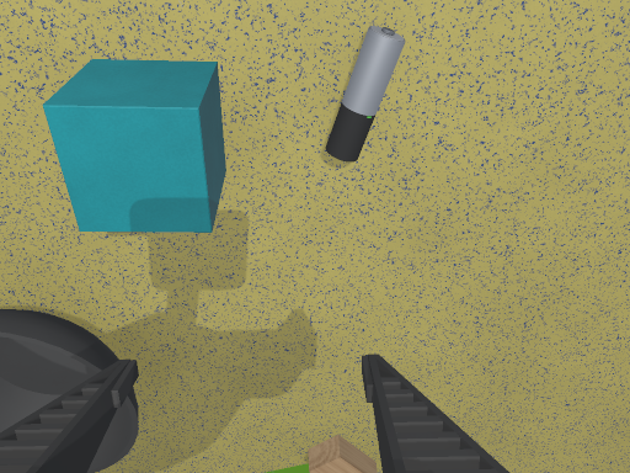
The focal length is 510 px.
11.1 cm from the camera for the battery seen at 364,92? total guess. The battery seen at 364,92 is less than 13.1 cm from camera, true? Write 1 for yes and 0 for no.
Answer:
0
